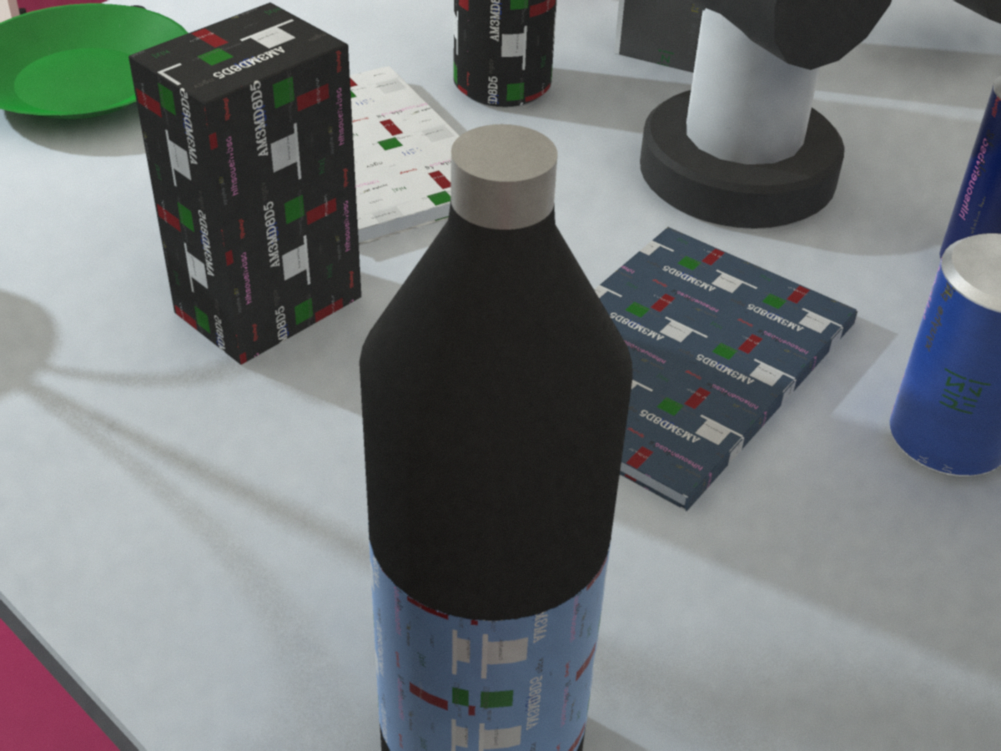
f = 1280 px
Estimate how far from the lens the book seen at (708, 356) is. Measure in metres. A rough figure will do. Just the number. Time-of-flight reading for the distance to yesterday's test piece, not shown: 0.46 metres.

0.76

